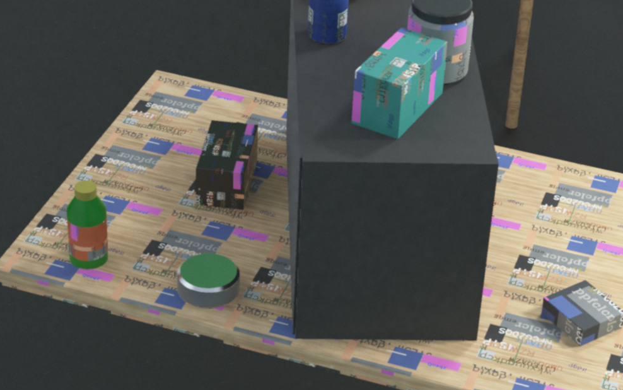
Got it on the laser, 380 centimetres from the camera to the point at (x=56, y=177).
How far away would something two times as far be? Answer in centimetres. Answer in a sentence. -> It works out to 760 centimetres.
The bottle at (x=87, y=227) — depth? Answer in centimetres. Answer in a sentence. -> Along the camera's viewing axis, the bottle at (x=87, y=227) is 234 centimetres out.
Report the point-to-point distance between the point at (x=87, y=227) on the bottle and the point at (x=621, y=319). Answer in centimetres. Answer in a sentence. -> The Euclidean distance from the point at (x=87, y=227) on the bottle to the point at (x=621, y=319) measures 73 centimetres.
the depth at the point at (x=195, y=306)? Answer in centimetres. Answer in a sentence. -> In camera coordinates, the point at (x=195, y=306) has a depth of 233 centimetres.
